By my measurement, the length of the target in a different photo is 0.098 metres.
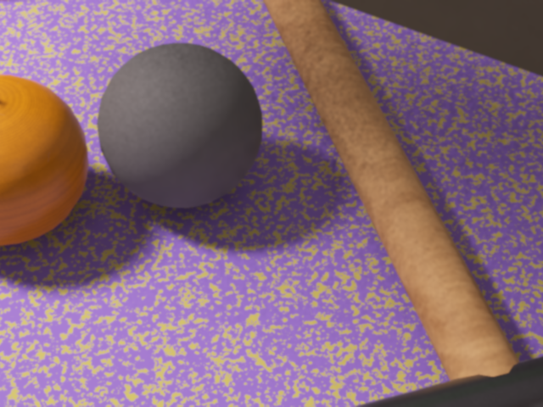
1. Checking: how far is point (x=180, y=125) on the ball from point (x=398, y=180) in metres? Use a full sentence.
Going straight from point (x=180, y=125) on the ball to point (x=398, y=180) covers 0.089 metres.
